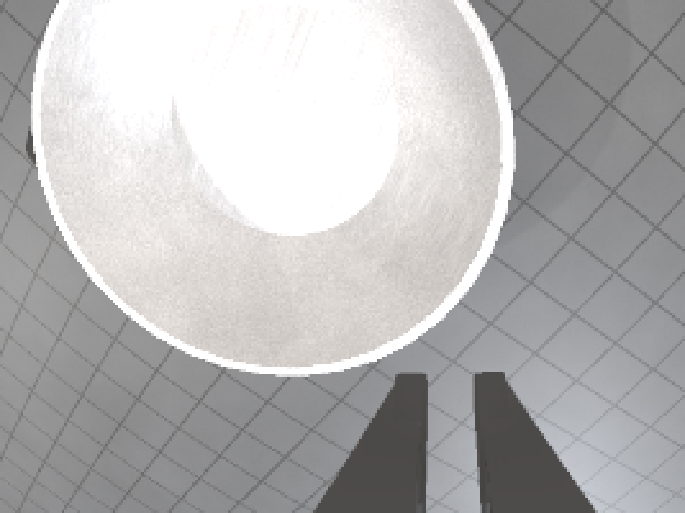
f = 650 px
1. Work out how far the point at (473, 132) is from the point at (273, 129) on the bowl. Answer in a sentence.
The straight-line distance between the point at (273, 129) on the bowl and the point at (473, 132) is 2.5 in.
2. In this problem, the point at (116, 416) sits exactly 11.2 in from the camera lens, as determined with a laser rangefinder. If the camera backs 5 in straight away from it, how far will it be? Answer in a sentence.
Going by the figure you gave, it's 16.2 in.
